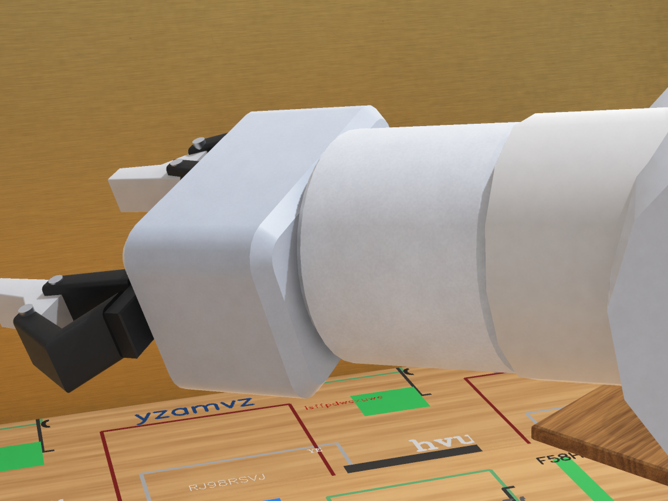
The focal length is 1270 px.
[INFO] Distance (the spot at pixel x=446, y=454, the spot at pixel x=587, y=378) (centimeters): 47.3
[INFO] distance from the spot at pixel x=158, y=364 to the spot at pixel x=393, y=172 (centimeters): 55.5
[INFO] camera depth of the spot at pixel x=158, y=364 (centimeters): 86.1
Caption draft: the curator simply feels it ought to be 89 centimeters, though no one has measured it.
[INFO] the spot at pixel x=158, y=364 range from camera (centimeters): 86.1
